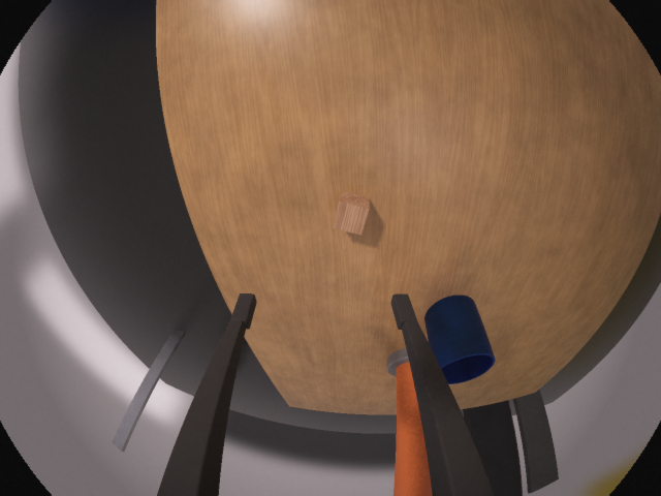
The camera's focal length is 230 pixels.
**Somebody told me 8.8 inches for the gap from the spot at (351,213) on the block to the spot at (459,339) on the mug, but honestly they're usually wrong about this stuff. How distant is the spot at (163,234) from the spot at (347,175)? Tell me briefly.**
Looks like 57.5 inches.

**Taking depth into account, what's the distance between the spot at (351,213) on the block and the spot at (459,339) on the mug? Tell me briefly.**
Somewhere around 7.6 inches.

